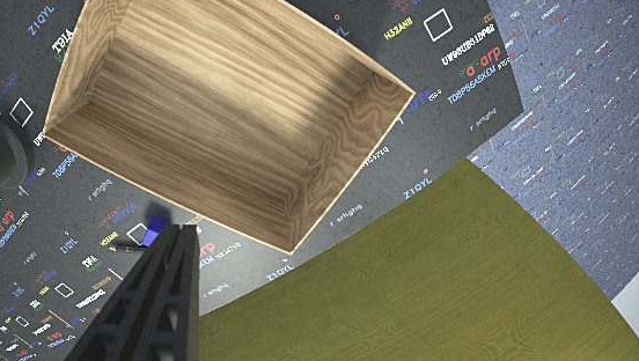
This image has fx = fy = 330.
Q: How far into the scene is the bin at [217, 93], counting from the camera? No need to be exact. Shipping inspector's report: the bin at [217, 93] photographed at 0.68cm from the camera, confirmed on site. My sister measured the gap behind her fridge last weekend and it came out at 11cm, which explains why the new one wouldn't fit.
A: 0.68cm can't be right. It looks like about 28cm.
